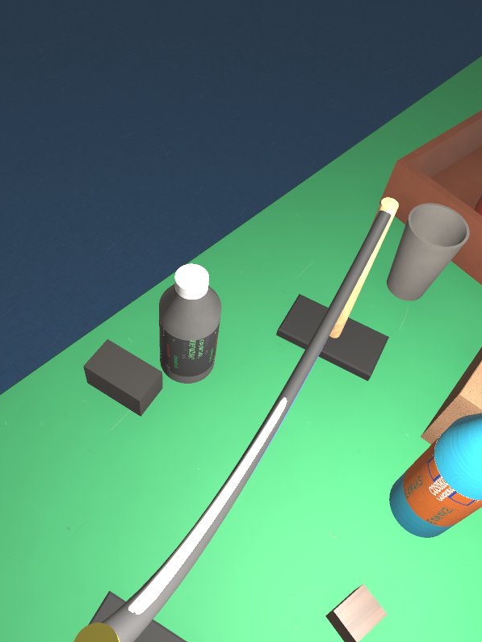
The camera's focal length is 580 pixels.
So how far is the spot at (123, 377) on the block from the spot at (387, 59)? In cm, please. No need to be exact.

194 centimeters

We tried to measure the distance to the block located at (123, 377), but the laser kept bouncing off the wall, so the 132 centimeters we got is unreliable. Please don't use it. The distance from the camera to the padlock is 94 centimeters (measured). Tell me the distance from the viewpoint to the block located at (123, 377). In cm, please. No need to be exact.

57 centimeters

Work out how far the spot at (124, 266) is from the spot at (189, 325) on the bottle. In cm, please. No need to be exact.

98 centimeters

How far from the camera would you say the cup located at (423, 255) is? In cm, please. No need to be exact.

63 centimeters

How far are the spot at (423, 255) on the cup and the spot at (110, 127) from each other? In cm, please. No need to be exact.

136 centimeters

